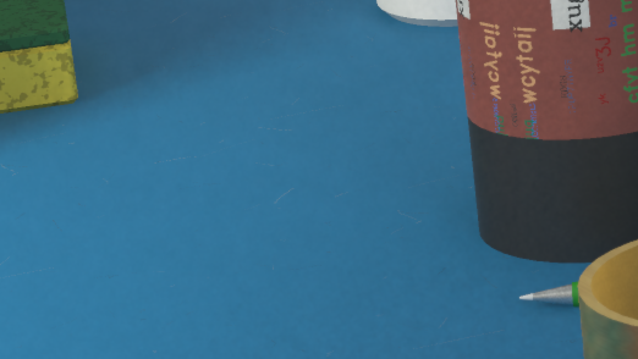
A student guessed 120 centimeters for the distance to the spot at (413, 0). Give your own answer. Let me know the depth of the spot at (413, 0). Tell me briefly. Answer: Along the camera's viewing axis, the spot at (413, 0) is 121.5 centimeters out.
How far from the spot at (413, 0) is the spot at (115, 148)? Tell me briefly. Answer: Measured point to point, the spot at (115, 148) and the spot at (413, 0) are 15.7 centimeters apart.
